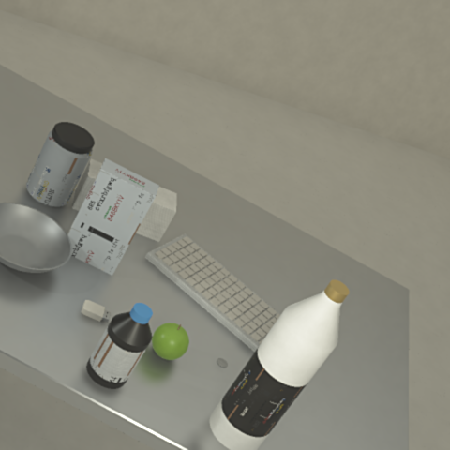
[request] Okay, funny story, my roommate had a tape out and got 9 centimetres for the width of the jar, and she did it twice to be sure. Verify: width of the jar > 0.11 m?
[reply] No.
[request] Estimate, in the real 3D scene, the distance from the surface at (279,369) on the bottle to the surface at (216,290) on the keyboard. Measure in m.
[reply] 0.43 m.
